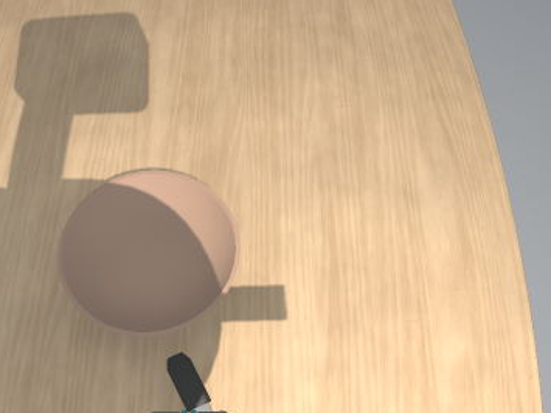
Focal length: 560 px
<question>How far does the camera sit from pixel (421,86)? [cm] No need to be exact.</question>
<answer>I'd estimate 47 centimetres.</answer>
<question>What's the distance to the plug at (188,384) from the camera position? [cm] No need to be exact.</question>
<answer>I'd say 32 centimetres.</answer>
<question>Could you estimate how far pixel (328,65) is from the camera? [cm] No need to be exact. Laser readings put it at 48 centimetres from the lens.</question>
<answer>48 centimetres.</answer>
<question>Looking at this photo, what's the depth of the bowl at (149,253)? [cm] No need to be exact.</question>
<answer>37 centimetres.</answer>
